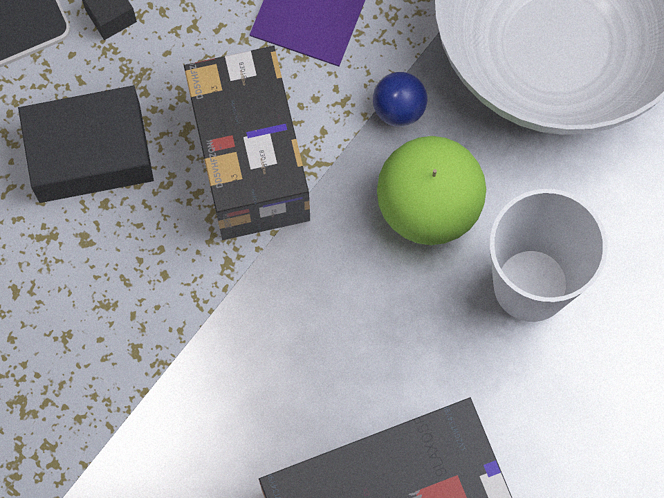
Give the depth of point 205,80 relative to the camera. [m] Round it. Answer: Along the camera's viewing axis, point 205,80 is 1.3 metres out.
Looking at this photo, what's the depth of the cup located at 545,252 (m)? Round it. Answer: The z-distance from the camera to the cup located at 545,252 is 1.3 metres.
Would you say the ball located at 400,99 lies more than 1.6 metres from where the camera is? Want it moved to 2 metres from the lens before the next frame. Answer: no
